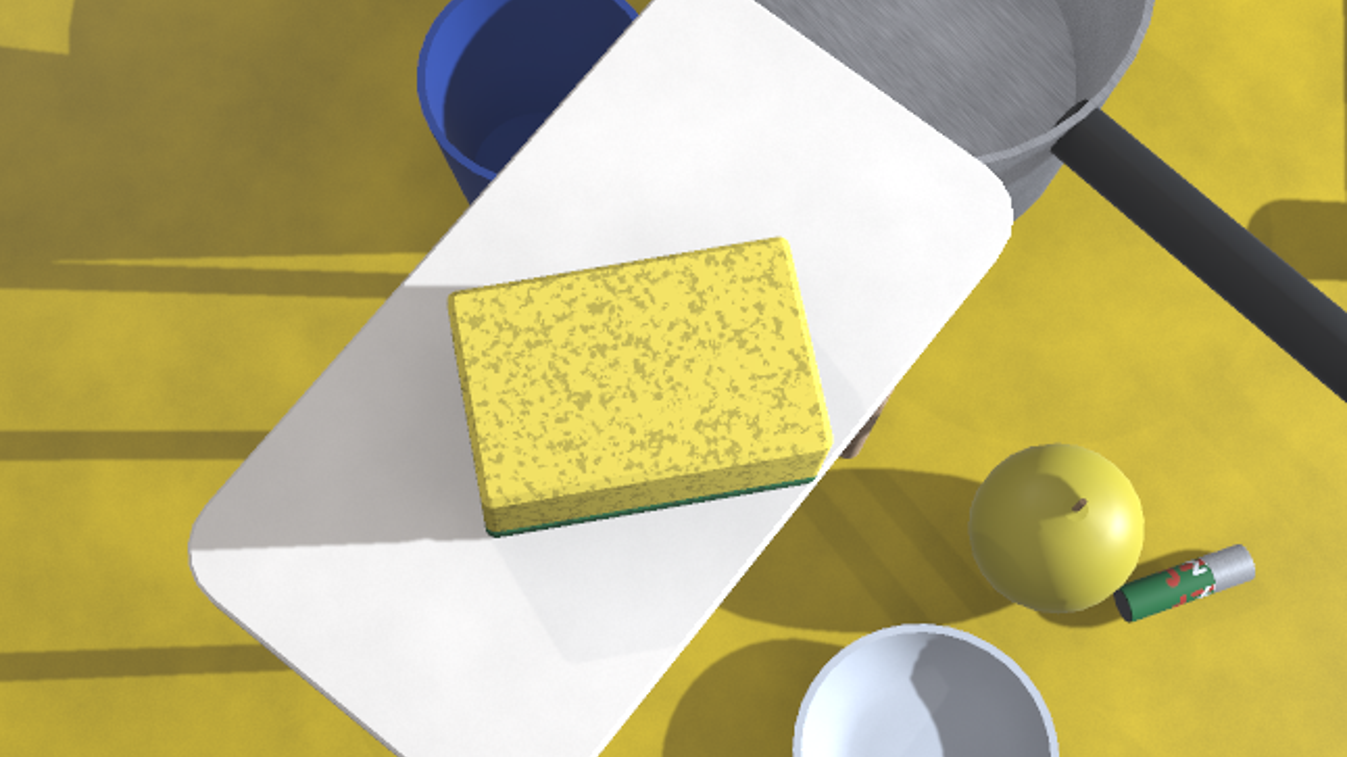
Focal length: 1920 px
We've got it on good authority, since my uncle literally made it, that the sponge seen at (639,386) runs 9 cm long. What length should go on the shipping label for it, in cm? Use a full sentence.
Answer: Along its longest axis, the sponge seen at (639,386) measures 9 cm.
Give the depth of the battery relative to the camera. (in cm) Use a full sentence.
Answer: Measured from the camera, the battery is 70.7 cm away.
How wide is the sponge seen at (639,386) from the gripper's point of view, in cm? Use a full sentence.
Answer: The sponge seen at (639,386) has a width of 6.4 cm.
